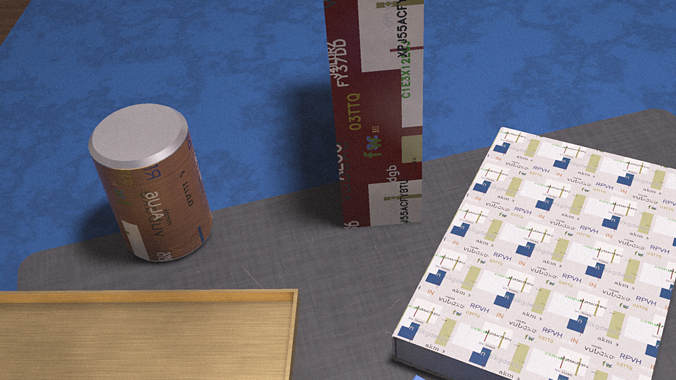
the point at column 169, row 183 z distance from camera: 22.3 inches
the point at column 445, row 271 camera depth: 21.9 inches
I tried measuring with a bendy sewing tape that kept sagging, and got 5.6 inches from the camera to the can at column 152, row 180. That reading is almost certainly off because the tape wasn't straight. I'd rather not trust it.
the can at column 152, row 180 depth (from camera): 21.9 inches
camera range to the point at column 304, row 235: 24.9 inches
